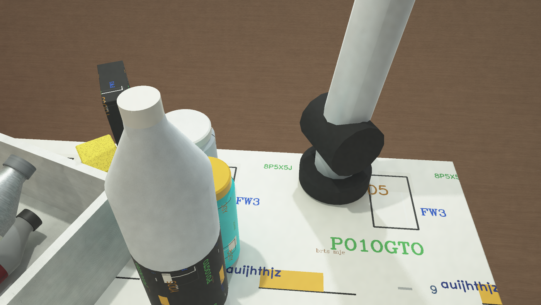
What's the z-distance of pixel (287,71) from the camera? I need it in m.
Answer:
2.017 metres
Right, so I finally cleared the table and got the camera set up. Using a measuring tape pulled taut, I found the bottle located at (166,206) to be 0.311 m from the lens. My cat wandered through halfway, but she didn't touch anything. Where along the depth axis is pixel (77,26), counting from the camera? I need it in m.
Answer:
2.352 metres
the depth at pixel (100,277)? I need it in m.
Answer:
0.5 metres
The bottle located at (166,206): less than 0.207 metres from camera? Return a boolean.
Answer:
false
